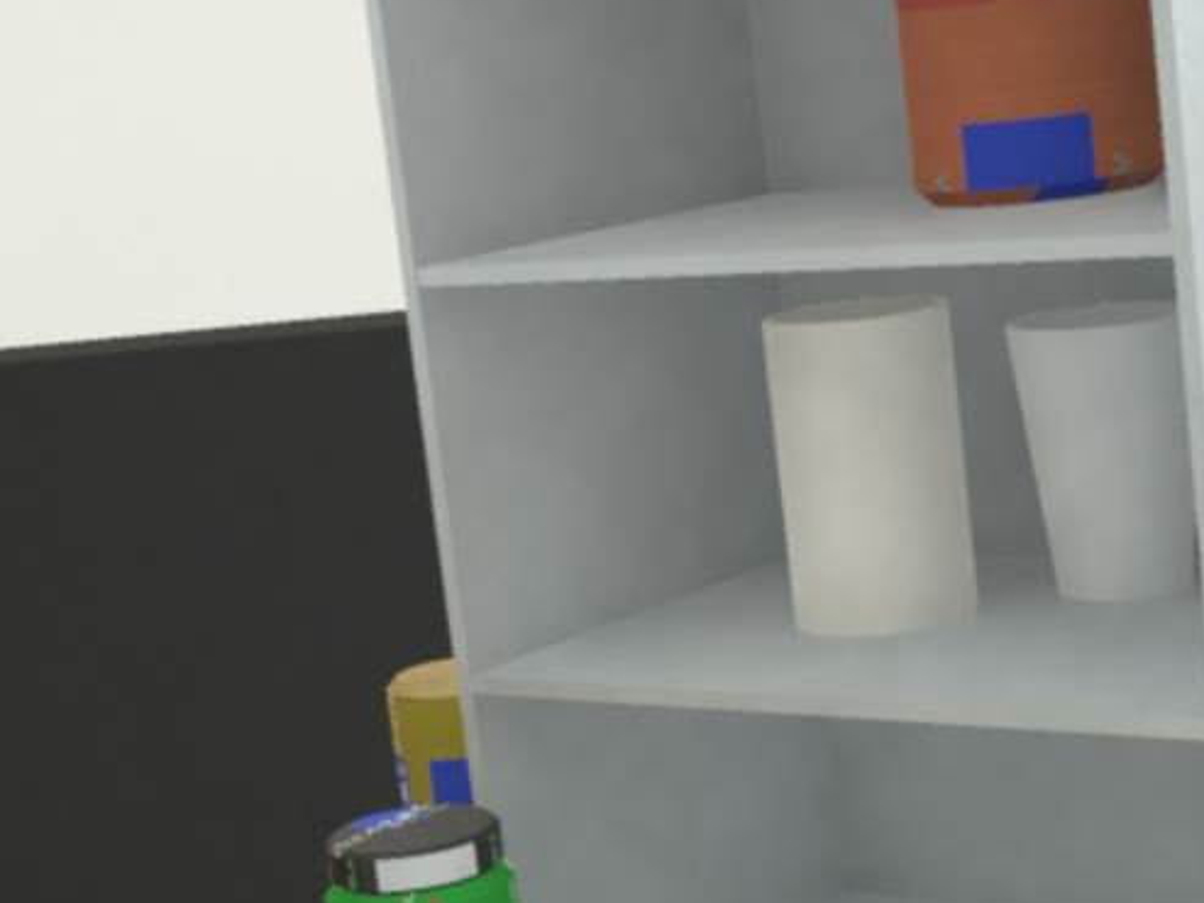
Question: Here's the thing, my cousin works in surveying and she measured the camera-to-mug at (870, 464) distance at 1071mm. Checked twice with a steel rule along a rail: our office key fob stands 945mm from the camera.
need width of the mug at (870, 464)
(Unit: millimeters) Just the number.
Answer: 65

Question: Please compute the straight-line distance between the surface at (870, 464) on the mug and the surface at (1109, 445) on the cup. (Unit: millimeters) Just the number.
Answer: 85

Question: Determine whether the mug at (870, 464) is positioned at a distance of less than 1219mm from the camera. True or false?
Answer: true

